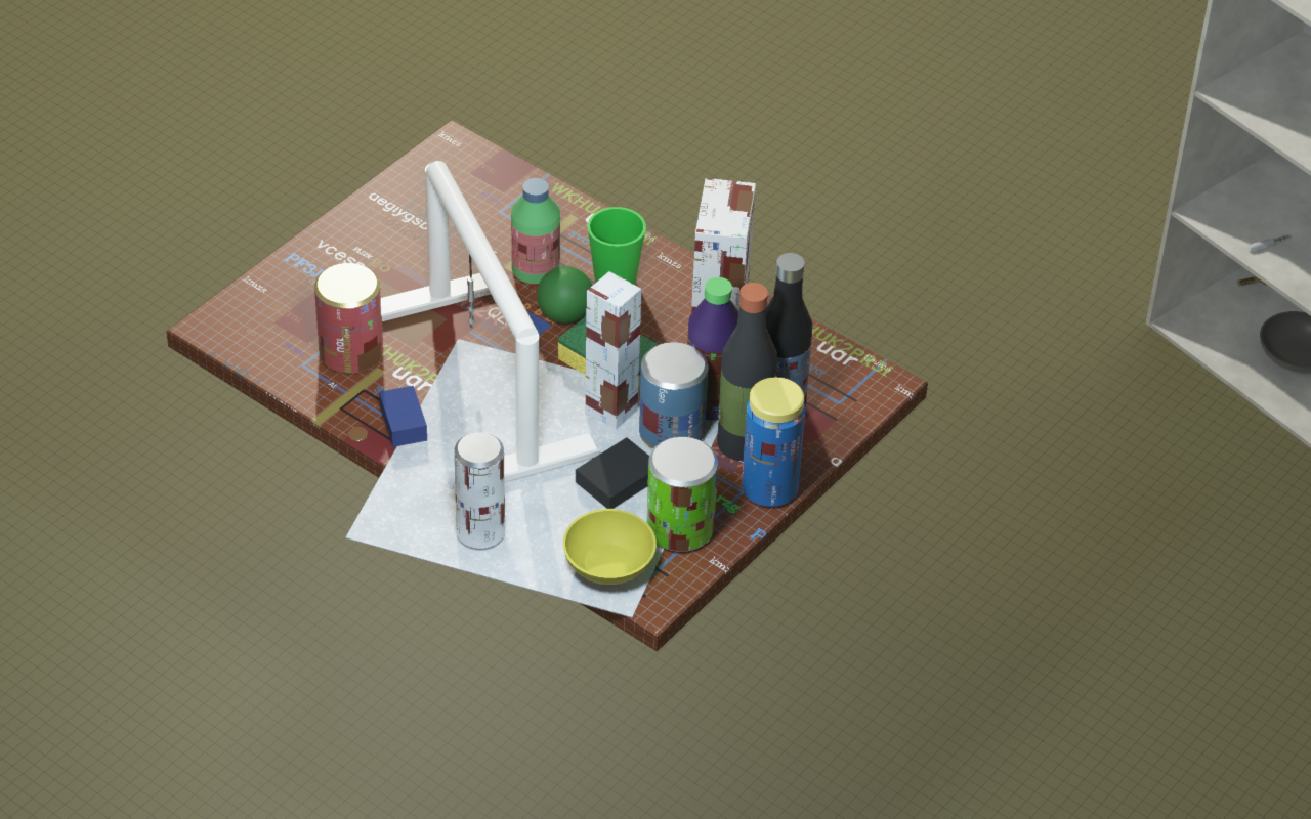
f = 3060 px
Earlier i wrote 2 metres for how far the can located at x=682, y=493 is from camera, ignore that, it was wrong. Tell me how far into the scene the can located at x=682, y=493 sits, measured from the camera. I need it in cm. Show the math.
Actual size ≈ 7.2 cm
Opposite edges: (647, 493), (715, 495)
Size in pixels = √((715 - 647)² + (495 - 493)²) = 68 px
Distance = focal length × actual size / size in pixels = 3060 × 7.2 / 68 = 324.0 cm
